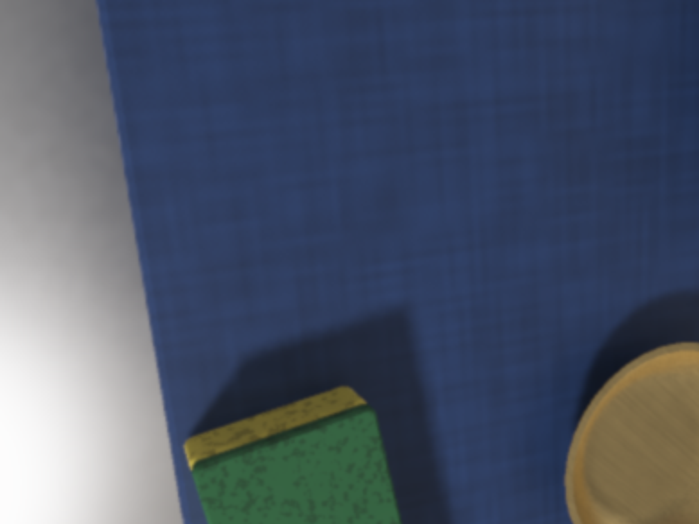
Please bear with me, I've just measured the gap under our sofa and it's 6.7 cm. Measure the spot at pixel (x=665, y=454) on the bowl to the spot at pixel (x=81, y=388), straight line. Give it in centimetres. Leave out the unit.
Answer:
76
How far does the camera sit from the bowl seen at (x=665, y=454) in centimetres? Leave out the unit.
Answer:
28.3
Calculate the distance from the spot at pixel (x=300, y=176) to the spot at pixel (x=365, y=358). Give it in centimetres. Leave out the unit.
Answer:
6.3
